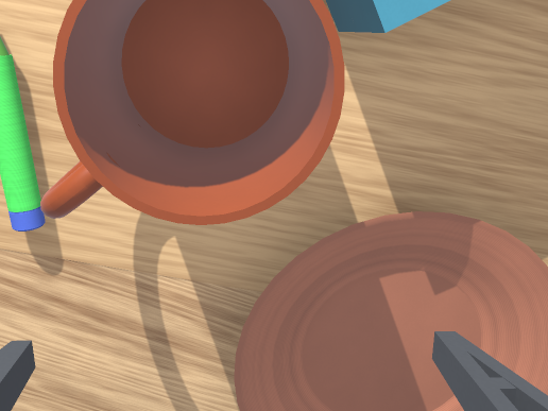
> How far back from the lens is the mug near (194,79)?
238 millimetres.
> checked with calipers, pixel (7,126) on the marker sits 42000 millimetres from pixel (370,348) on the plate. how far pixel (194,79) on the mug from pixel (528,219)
187 millimetres.
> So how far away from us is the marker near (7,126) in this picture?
225 millimetres.
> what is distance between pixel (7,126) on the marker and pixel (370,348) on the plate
42000 millimetres can't be right. It looks like about 219 millimetres.
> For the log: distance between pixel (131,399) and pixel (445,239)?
194 millimetres.
